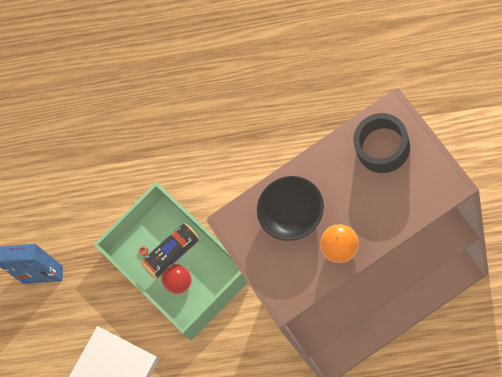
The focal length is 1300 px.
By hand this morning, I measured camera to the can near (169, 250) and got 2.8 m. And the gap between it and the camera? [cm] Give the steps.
Distance from the camera = 280.0 cm, as given
Answer: 280.0 cm
